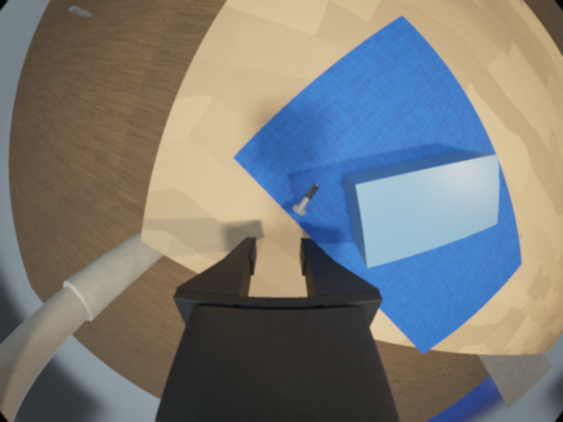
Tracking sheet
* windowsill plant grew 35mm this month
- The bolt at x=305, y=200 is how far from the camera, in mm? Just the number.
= 161
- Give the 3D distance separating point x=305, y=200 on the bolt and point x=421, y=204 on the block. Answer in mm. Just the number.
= 85
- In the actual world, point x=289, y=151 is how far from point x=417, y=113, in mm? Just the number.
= 113
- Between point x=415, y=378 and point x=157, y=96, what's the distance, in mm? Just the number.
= 3397
